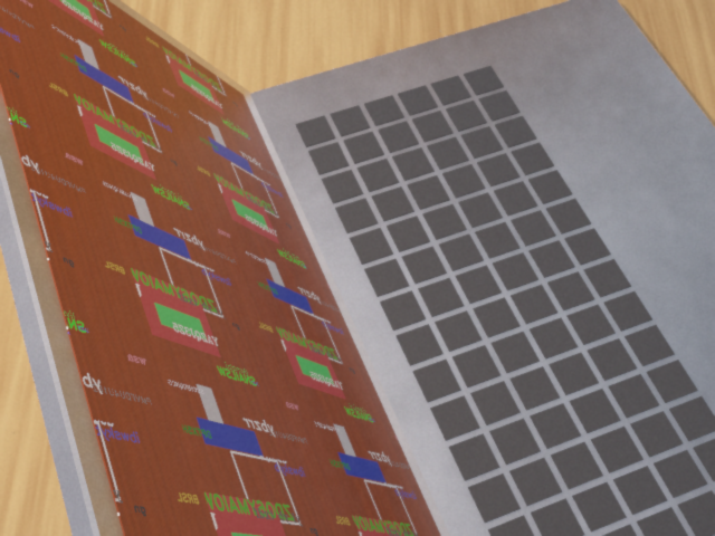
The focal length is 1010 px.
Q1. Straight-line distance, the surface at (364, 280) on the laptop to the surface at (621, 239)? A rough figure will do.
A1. 12 centimetres

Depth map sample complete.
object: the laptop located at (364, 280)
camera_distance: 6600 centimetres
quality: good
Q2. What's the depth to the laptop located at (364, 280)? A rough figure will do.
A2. 6600 centimetres can't be right. It looks like about 47 centimetres.

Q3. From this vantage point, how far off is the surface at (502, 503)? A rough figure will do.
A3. 41 centimetres

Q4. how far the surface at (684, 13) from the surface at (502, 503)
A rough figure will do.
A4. 32 centimetres

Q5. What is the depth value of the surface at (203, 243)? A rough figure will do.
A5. 37 centimetres

